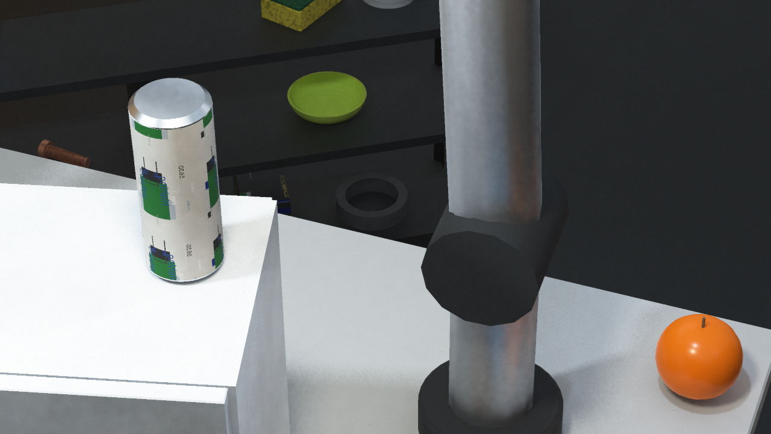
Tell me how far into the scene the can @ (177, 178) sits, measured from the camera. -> approximately 1.22 meters
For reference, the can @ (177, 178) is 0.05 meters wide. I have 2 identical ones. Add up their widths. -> 0.1 meters
